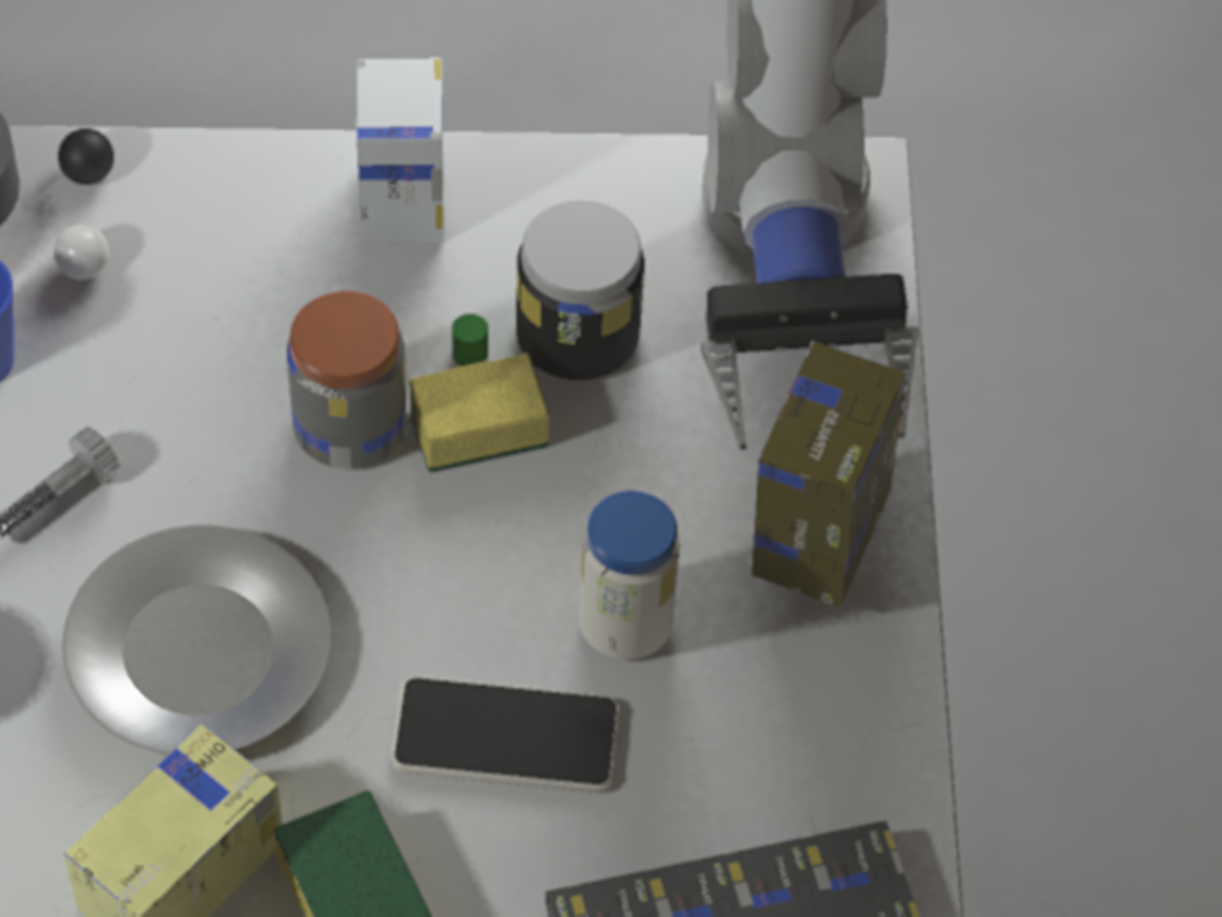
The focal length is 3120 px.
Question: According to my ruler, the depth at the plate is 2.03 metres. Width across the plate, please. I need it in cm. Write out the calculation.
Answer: Depth ≈ 203.0 cm (your figure)
Endpoints: (64, 649), (328, 627)
Size in the image = sqrt((328 - 64)^2 + (649 - 627)^2) = 265 px
Physical size = depth * size in the image / focal length = 203.0 * 265 / 3120 = 17.2 cm
